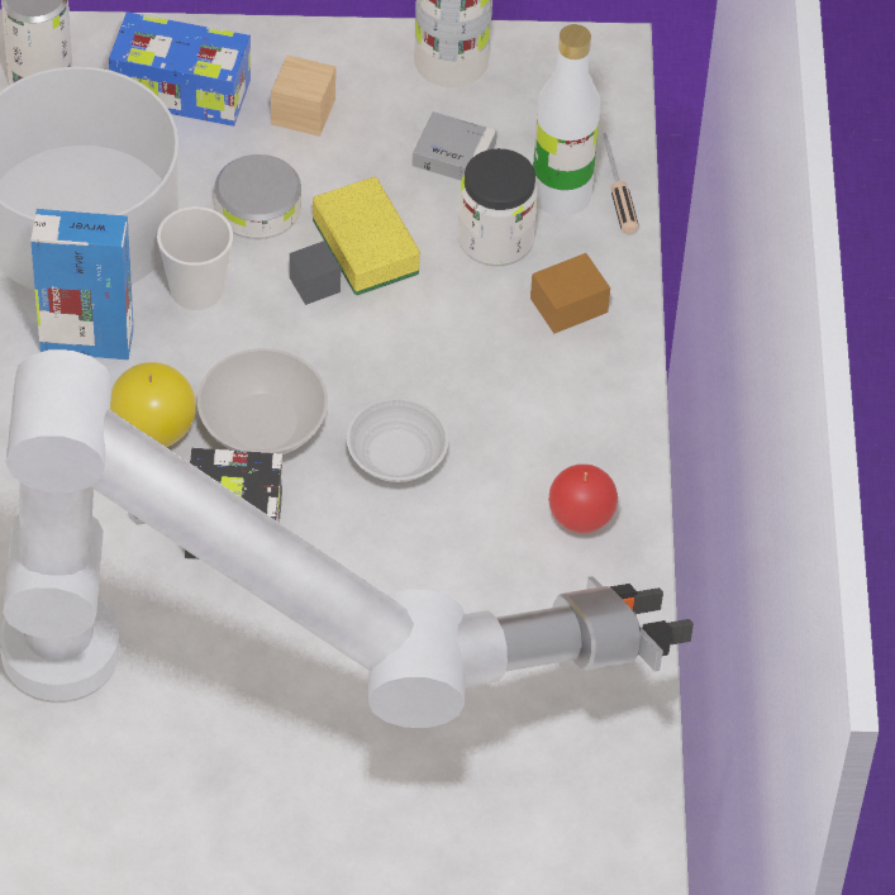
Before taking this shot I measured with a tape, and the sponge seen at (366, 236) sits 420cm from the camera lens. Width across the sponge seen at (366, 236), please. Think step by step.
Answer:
Depth = 420.0 cm (given)
Endpoints: (333, 254), (399, 216)
Span in the image = √((399 − 333)² + (254 − 216)²) = 76 px
Focal length ≈ 3740 px
Real span = depth × span in the image ÷ focal length = 420.0 × 76 ÷ 3740 = 8.5 cm
